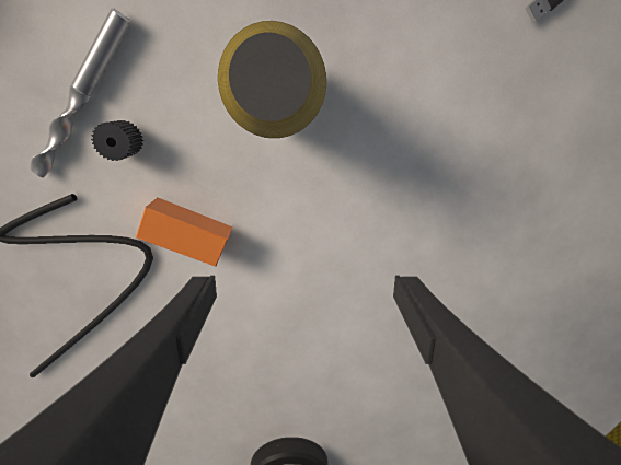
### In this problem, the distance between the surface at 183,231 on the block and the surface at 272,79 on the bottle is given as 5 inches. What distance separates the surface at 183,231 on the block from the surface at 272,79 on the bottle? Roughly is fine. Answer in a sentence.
From the surface at 183,231 on the block to the surface at 272,79 on the bottle it is 5 inches.

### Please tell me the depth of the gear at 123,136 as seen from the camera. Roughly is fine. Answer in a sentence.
The z-distance from the camera to the gear at 123,136 is 7 inches.

